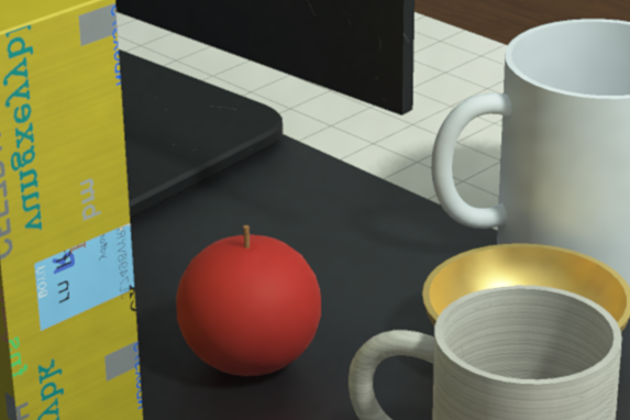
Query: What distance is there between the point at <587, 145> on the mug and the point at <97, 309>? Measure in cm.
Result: Approx. 26.1 centimetres.
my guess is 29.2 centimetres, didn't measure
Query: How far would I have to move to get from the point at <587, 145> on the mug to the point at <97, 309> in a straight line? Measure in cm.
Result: Approx. 26.1 centimetres.
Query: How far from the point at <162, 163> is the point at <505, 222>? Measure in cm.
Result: Approx. 19.8 centimetres.
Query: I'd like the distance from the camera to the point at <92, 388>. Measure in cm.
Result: Approx. 79.1 centimetres.
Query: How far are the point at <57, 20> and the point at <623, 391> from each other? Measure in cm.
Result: Approx. 32 centimetres.
